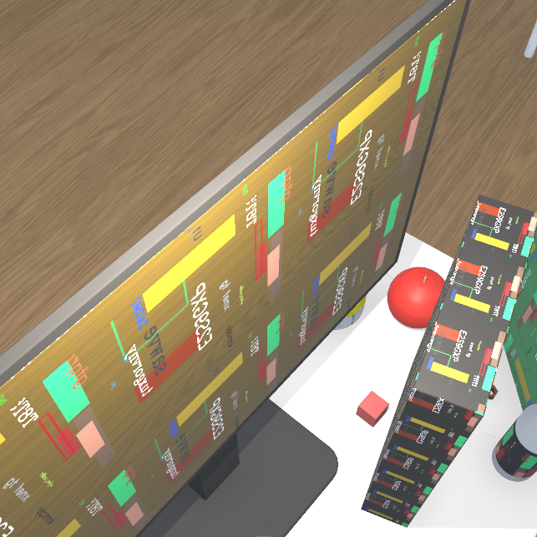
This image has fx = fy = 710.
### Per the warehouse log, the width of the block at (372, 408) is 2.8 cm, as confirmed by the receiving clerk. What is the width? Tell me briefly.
The true width of the block at (372, 408) is 2.8 cm.

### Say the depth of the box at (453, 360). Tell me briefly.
The camera sees the box at (453, 360) at a depth of 53.5 cm.

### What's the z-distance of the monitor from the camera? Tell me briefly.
The monitor has a depth from the camera of 50.2 cm.

